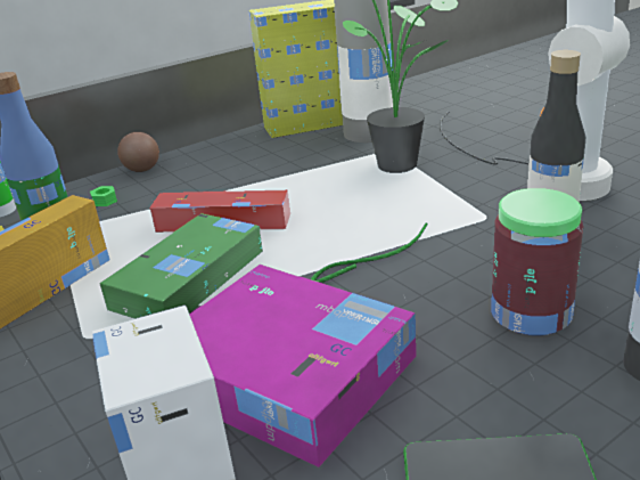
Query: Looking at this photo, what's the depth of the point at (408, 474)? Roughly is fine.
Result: 55 cm
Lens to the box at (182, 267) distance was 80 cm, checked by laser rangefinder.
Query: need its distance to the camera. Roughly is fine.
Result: 80 cm
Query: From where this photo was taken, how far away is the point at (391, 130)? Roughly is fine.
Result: 102 cm
